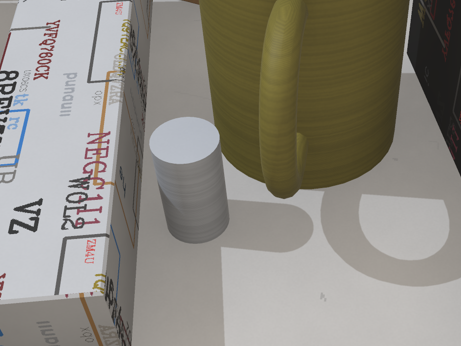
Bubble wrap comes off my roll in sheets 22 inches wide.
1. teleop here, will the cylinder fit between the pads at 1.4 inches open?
yes
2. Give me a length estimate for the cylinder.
about 1.6 inches
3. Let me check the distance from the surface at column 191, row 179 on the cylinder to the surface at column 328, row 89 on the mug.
about 2 inches
